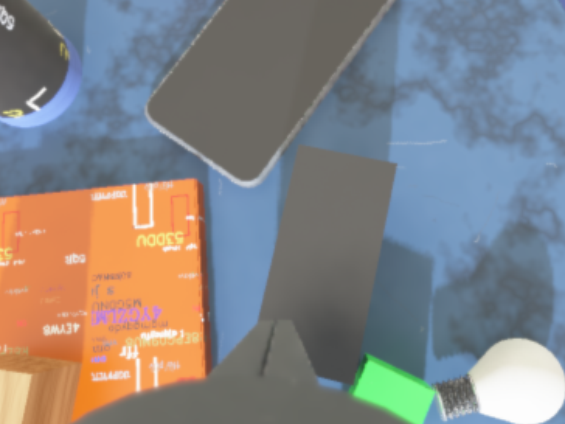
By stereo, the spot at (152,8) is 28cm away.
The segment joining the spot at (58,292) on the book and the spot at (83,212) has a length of 3.7cm.
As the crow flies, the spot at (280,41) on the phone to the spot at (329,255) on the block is 11.9cm.
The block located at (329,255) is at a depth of 19.9cm.
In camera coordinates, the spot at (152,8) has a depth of 28cm.
